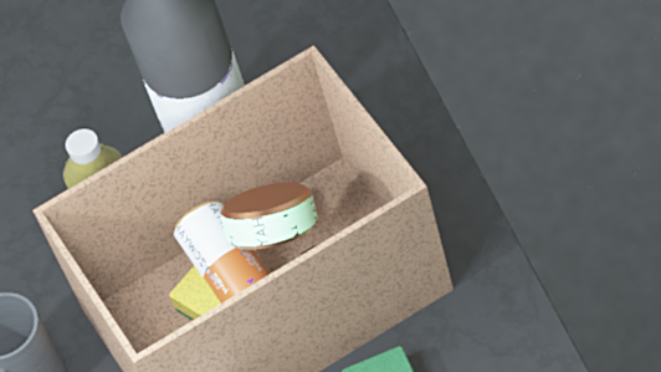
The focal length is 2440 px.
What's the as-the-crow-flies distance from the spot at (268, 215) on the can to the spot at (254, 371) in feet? 0.5 ft
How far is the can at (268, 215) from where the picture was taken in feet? 7.1 ft
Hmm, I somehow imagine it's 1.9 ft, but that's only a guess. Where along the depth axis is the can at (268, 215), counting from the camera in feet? 7.1 ft
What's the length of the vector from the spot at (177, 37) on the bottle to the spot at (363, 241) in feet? 0.8 ft
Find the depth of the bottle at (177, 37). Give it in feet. 7.2 ft
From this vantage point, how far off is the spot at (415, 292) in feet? 7.4 ft
